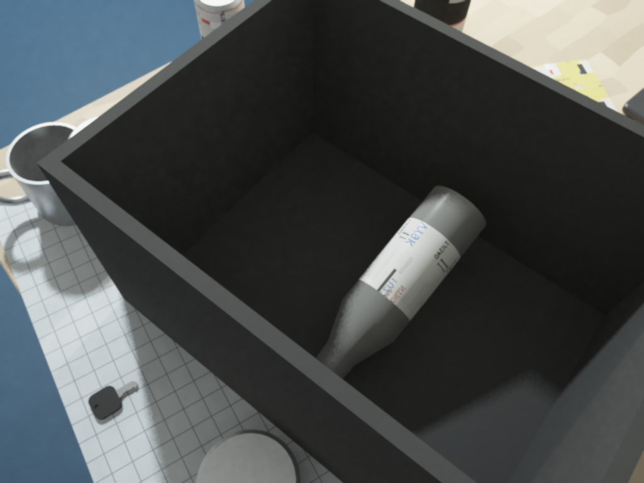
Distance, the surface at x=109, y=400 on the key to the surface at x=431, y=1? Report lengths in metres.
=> 0.572 m
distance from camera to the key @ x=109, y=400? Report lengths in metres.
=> 0.527 m
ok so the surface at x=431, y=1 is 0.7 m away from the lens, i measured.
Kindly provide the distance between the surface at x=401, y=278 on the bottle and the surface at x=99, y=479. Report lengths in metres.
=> 0.311 m
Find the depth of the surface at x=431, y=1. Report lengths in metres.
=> 0.7 m
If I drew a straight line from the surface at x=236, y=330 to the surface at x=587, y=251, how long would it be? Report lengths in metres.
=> 0.35 m
